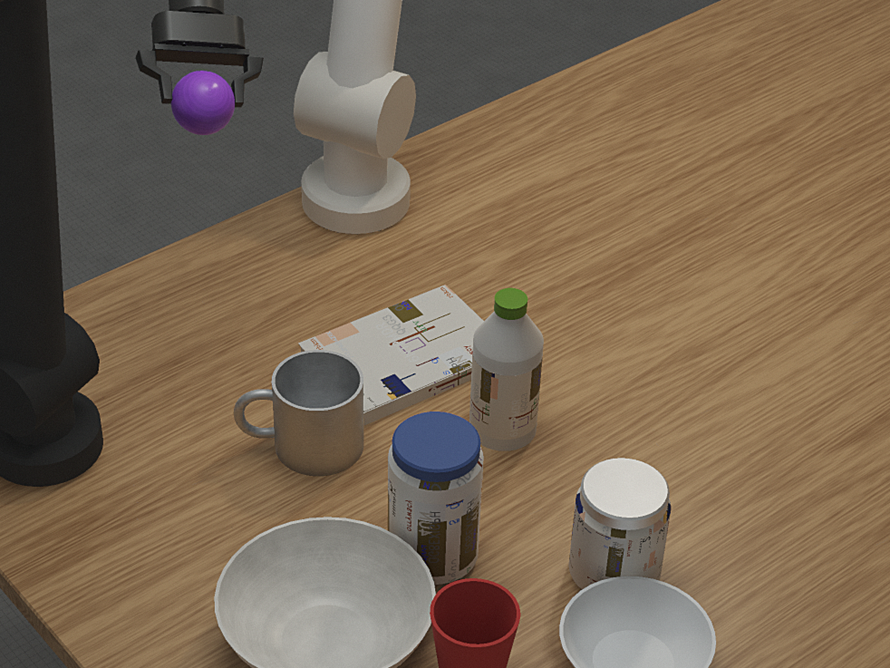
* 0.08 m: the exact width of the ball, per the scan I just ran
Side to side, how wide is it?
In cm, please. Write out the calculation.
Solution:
Actual size = 8.0 cm (given)
No estimate is needed, so the answer is 8.0 cm.
